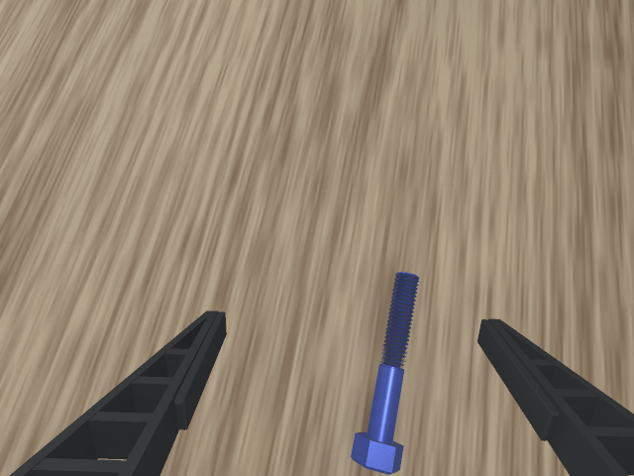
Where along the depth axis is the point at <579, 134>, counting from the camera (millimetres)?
Roughly 149 mm
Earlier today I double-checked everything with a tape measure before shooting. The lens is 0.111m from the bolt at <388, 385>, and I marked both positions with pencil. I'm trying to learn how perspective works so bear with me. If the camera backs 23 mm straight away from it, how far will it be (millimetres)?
134 mm
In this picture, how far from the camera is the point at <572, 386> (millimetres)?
Roughly 80 mm
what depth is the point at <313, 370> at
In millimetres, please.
Roughly 122 mm
